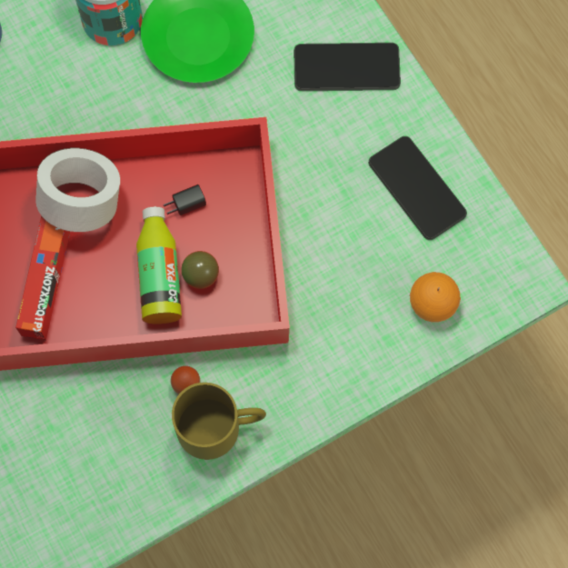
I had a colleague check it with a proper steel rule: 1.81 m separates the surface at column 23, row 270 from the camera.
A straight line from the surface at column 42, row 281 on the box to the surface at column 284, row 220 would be 0.34 m long.
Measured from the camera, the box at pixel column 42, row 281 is 1.76 m away.
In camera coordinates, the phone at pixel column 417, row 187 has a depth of 1.85 m.
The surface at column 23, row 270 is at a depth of 1.81 m.
